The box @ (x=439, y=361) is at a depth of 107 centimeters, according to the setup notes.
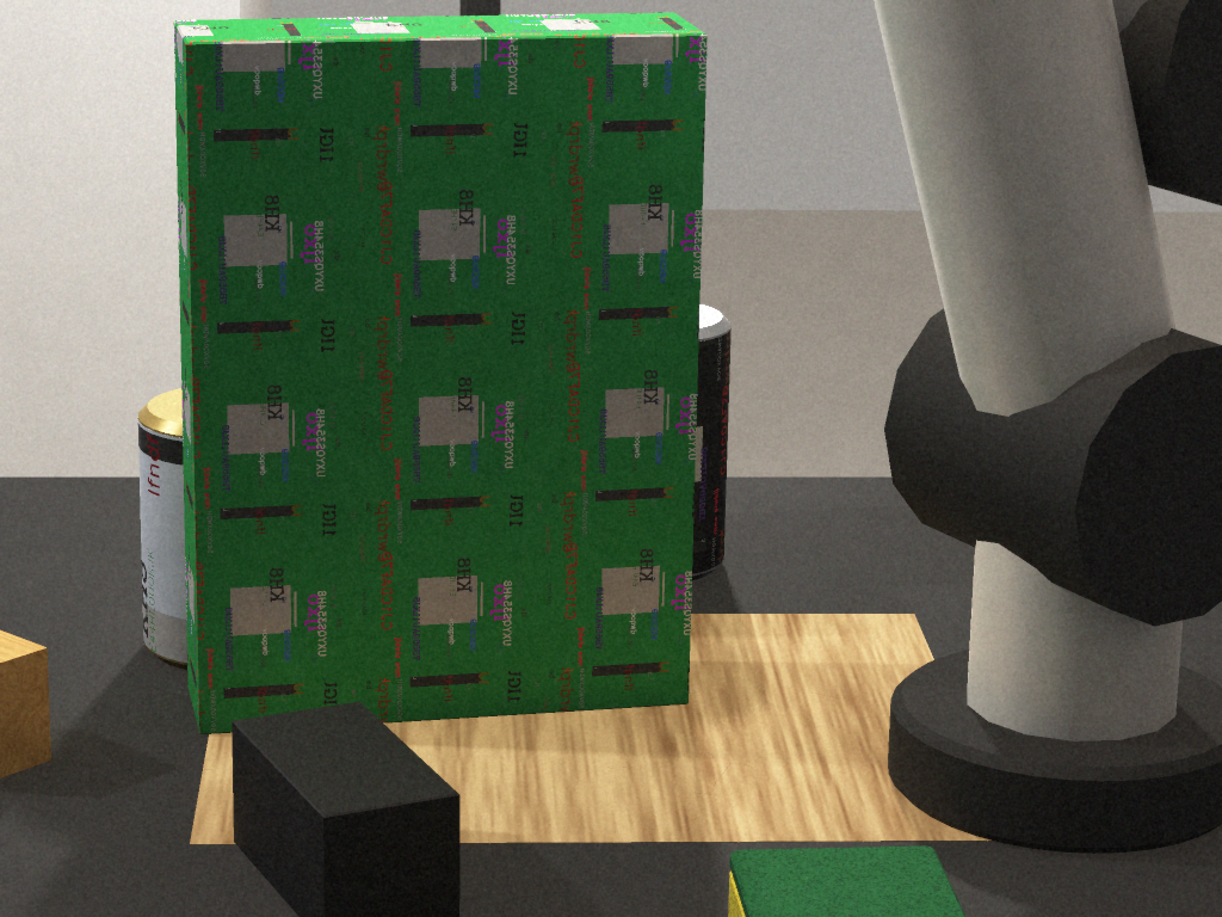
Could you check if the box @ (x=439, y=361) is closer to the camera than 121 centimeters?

yes

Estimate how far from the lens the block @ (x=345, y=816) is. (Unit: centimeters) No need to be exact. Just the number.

93

